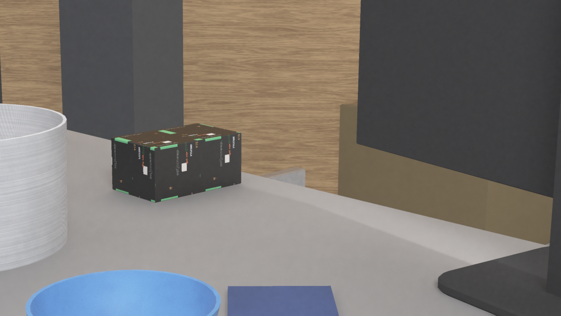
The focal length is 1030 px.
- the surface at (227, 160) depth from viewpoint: 1.175 meters.
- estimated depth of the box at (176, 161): 1.121 meters.
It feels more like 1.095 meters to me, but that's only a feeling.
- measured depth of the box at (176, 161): 1.121 meters.
